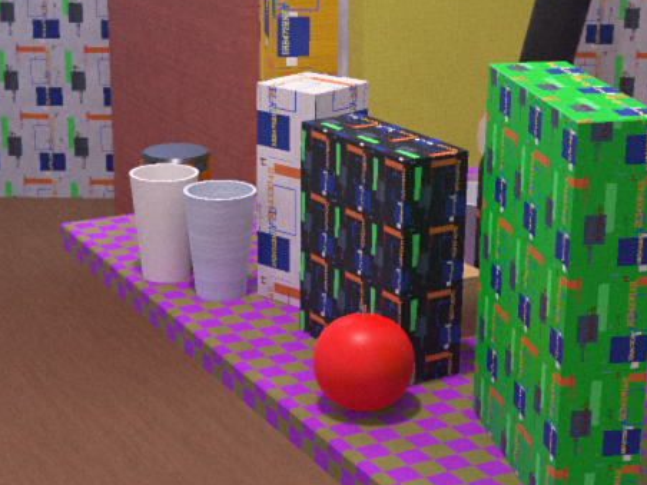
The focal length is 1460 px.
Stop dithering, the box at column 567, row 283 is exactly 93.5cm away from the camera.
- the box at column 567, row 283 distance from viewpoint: 93.5cm.
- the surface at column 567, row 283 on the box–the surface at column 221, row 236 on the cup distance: 50.5cm.
